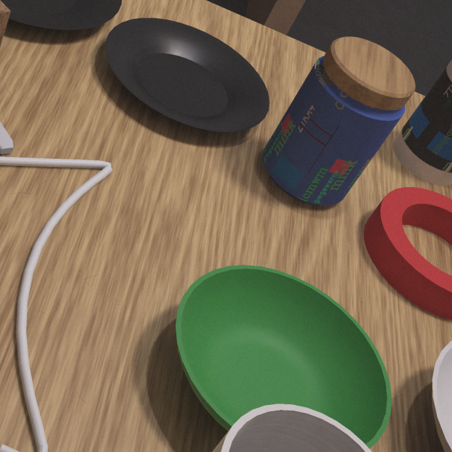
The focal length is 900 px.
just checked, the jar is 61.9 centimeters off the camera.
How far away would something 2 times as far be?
123.8 centimeters.
